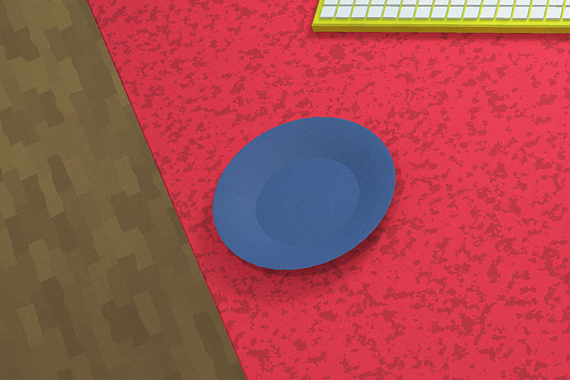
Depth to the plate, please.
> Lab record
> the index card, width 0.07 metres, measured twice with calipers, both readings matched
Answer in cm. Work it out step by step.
Physical size ≈ 20.3 cm
Endpoints: (217, 230), (390, 156)
Size in pixels = √((390 - 217)² + (230 - 156)²) = 188 px
Focal length ≈ 2150 px
Depth = focal length × physical size / size in pixels = 2150 × 20.3 / 188 = 232.2 cm
